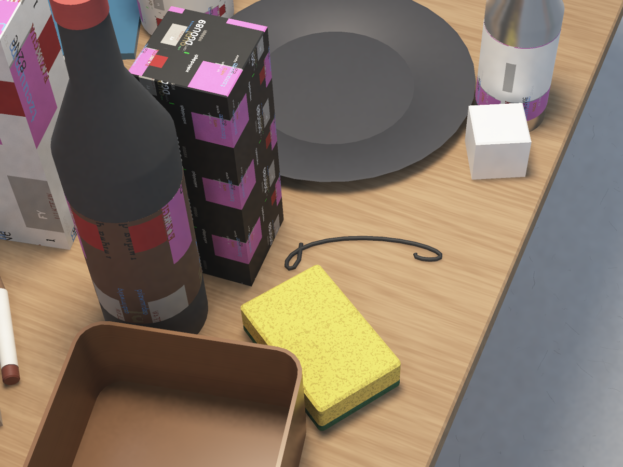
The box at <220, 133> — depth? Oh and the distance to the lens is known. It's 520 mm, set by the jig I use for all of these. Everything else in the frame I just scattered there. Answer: 520 mm
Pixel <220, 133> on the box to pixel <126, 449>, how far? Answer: 166 mm
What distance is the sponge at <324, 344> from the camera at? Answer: 562 mm
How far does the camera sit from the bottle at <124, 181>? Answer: 480 mm
